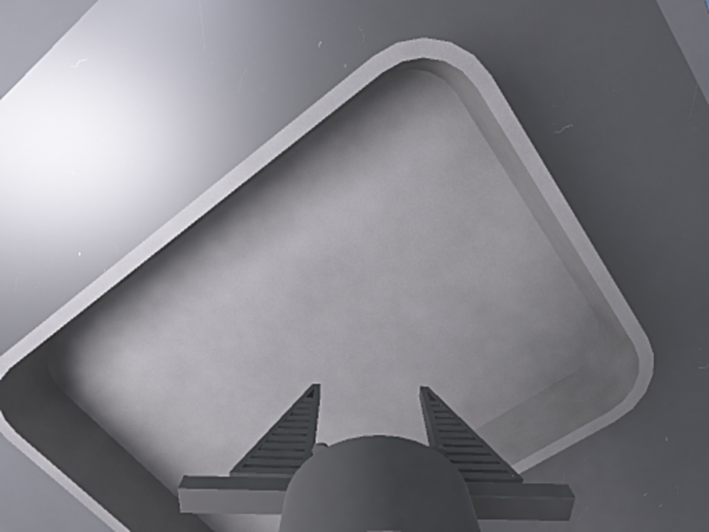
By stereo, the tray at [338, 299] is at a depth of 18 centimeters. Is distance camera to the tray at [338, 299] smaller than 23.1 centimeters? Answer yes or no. yes
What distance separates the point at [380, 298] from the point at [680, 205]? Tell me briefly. 12.1 centimeters
